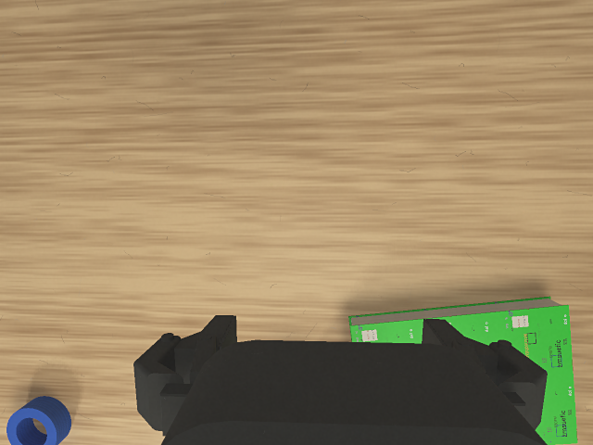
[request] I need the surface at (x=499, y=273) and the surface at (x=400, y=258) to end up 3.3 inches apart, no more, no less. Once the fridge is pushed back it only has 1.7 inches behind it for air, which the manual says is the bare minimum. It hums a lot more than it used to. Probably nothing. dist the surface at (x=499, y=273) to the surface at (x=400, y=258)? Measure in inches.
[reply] 3.4 inches
